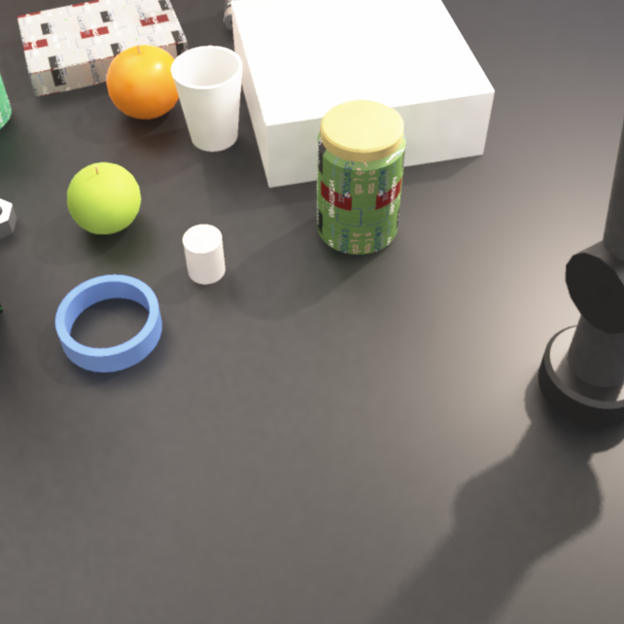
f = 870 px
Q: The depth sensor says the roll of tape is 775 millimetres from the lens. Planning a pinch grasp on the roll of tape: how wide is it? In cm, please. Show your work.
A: Depth ≈ 77.5 cm, as given
Edge pixels: (61, 339), (157, 307)
Span in pixels = √((157 − 61)² + (339 − 307)²) = 101 px
Physical span = depth × span in pixels / focal length = 77.5 × 101 / 870 = 9.0 cm
